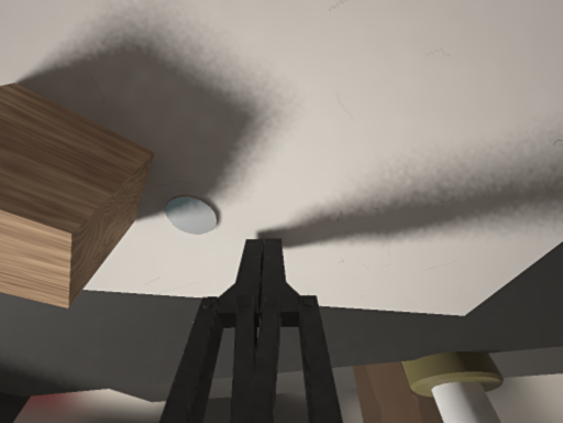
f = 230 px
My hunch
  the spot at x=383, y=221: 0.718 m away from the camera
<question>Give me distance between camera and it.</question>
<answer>about 0.118 m</answer>
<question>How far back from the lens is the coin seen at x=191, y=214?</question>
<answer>about 0.115 m</answer>
